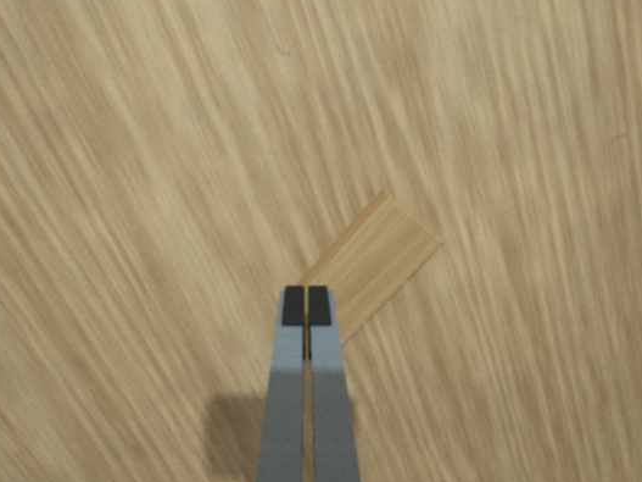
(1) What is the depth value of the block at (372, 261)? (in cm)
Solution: 17 cm
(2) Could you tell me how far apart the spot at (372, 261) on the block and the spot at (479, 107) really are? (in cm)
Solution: 7 cm
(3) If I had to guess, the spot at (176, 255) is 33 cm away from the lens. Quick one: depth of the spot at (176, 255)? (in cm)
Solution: 18 cm
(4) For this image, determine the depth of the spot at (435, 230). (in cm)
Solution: 18 cm
